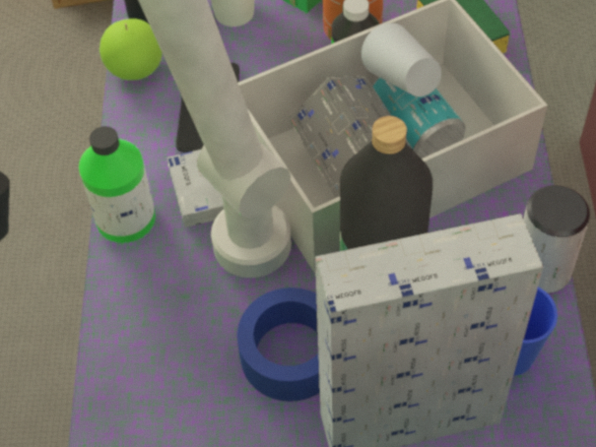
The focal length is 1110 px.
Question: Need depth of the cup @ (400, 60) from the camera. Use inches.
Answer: 48.6

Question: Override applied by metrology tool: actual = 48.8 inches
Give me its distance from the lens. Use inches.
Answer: 48.8

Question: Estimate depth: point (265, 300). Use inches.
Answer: 46.9

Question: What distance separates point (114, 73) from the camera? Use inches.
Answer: 55.3

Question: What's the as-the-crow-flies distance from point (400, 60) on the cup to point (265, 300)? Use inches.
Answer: 12.2

